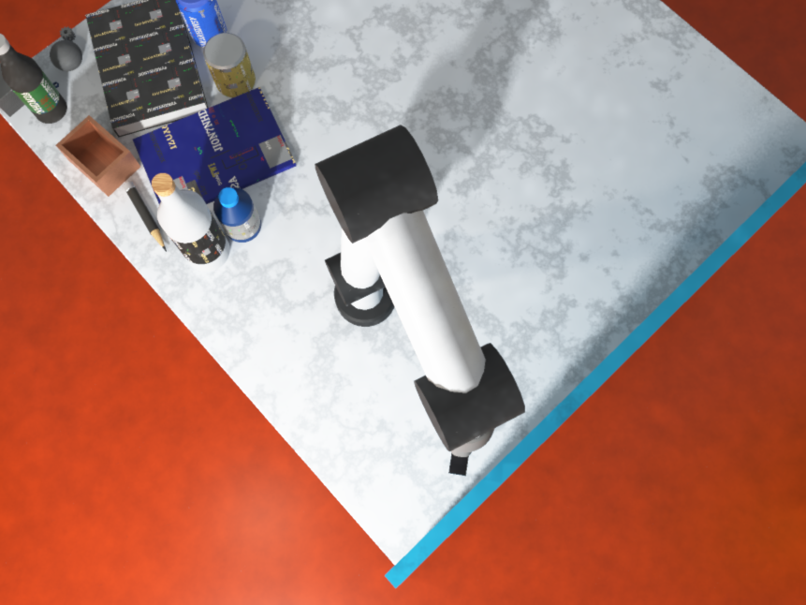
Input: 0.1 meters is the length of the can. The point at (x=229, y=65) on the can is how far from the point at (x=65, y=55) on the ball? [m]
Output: 0.3
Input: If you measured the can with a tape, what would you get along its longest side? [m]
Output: 0.1
